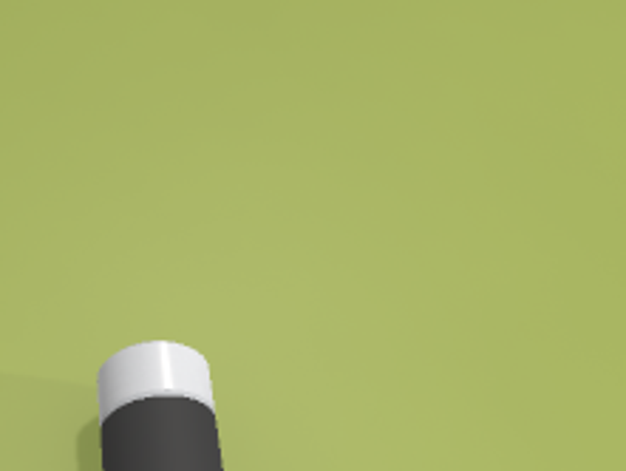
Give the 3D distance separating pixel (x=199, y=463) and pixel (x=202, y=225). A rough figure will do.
0.06 m
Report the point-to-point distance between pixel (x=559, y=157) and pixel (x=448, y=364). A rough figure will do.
0.07 m
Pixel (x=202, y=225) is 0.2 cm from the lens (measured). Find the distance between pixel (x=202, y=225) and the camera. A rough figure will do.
Roughly 0.2 m. The 0.2 cm figure must have the wrong number or unit.
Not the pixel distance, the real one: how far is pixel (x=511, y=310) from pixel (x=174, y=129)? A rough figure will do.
0.08 m
